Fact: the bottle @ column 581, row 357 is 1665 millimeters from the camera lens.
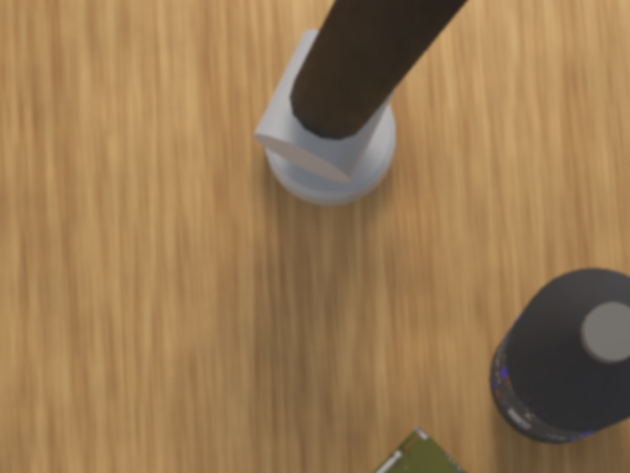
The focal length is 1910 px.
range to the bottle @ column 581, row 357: 1665 millimeters
